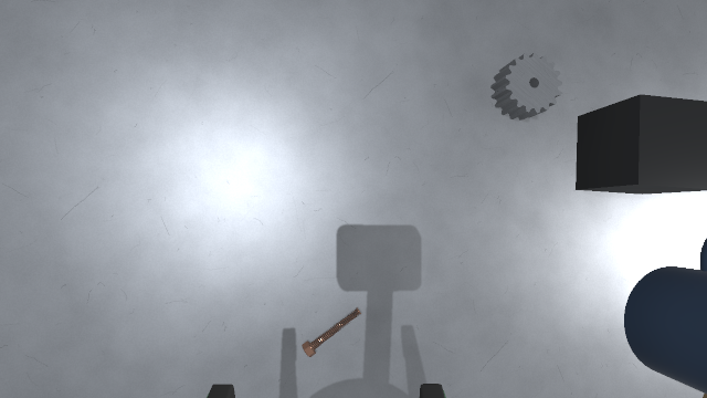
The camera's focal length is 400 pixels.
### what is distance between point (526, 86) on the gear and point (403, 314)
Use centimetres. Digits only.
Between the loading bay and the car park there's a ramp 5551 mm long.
15.7

